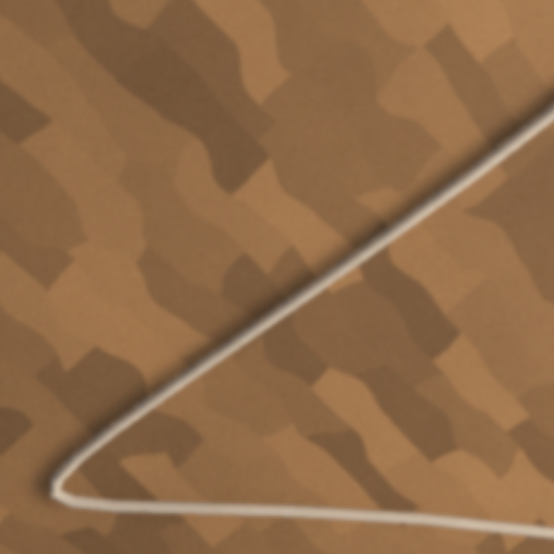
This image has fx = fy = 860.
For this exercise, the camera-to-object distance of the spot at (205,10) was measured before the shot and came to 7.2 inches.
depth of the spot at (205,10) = 7.2 inches
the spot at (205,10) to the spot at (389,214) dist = 2.3 inches
